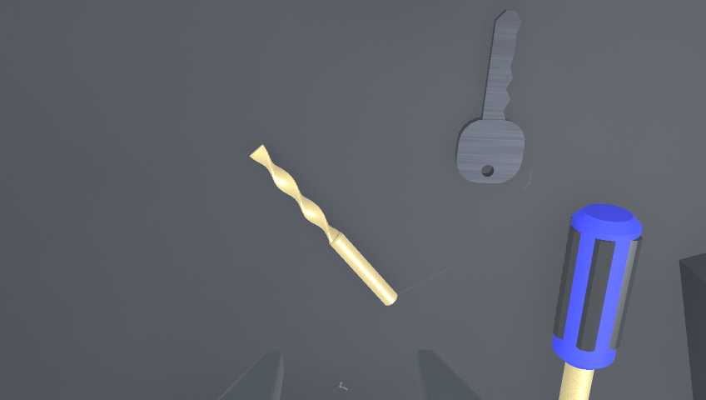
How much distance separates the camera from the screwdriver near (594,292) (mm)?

179 mm

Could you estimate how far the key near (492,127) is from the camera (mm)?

177 mm

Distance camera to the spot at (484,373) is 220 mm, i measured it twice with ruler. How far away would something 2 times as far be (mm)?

440 mm

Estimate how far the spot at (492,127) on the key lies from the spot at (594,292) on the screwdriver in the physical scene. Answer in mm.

61 mm

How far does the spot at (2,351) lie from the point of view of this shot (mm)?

213 mm

